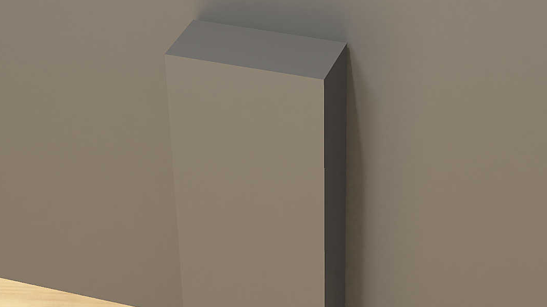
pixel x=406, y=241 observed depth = 51.2 cm
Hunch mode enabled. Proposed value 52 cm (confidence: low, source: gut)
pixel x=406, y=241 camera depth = 51.2 cm
